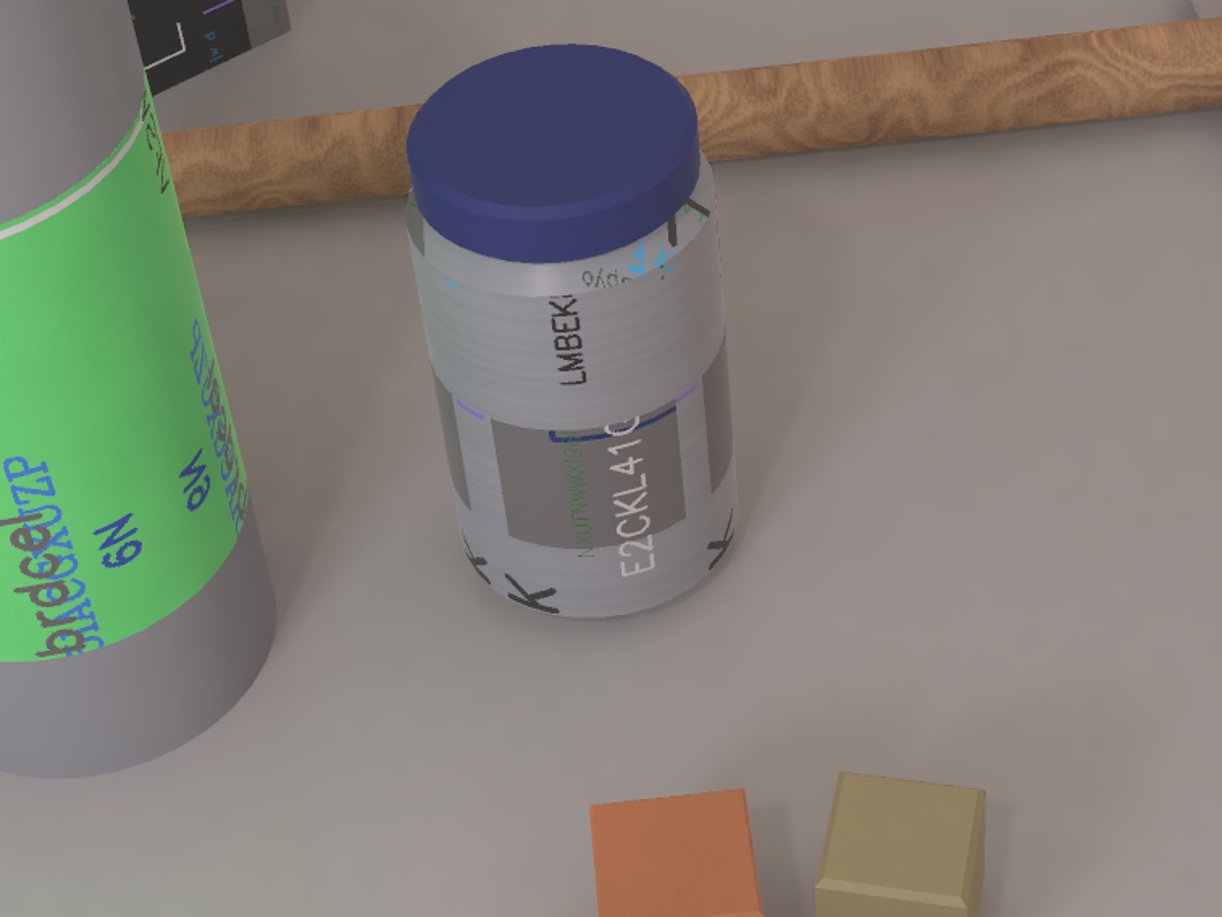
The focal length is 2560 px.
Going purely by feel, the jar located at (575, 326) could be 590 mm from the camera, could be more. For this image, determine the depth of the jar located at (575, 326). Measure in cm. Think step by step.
Real size ≈ 6.5 cm
Opposite edges: (428, 349), (723, 312)
Size in the image = √((723 − 428)² + (349 − 312)²) = 297 px
Depth = focal length × real size ÷ size in the image = 2560 × 6.5 ÷ 297 = 56.0 cm
